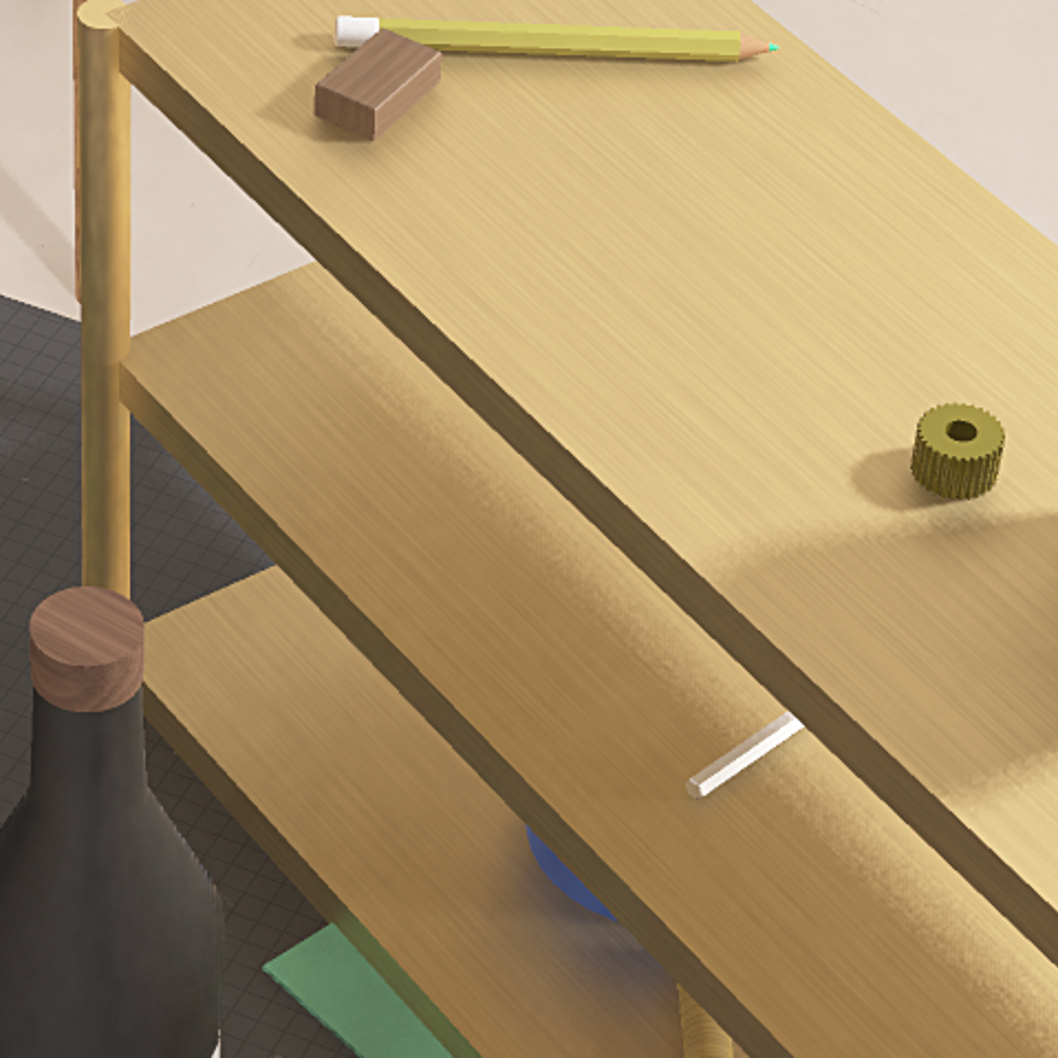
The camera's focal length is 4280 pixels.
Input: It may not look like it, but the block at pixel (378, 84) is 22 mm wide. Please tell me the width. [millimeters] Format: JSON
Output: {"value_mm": 22}
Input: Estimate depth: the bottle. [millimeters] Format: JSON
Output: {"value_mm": 999}
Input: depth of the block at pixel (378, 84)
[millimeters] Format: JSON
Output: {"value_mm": 1115}
